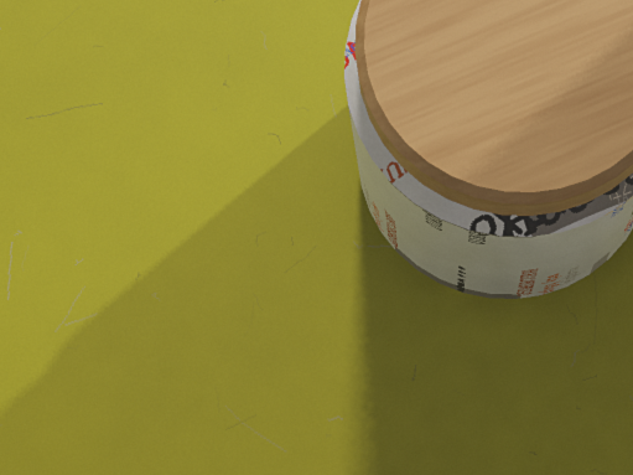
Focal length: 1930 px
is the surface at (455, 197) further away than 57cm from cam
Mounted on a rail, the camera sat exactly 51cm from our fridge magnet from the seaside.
No.
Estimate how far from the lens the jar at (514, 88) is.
Roughly 39cm.
